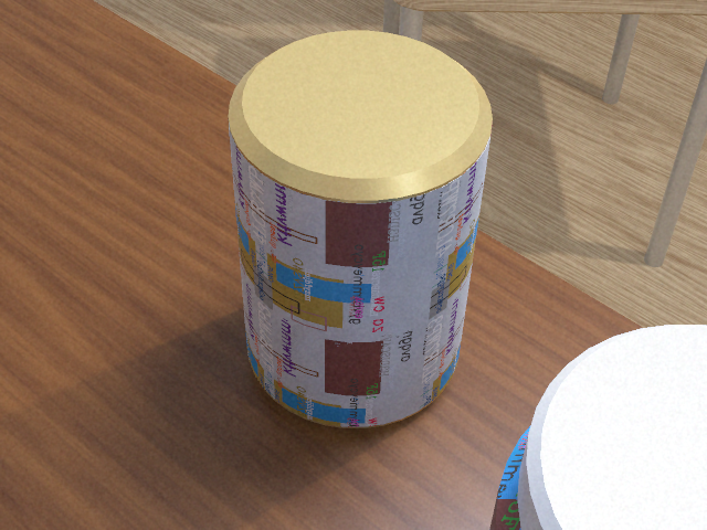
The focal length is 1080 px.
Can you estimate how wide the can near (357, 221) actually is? Maybe 0.071 metres.
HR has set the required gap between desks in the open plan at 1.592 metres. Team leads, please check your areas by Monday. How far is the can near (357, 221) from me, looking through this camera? Maybe 0.284 metres.
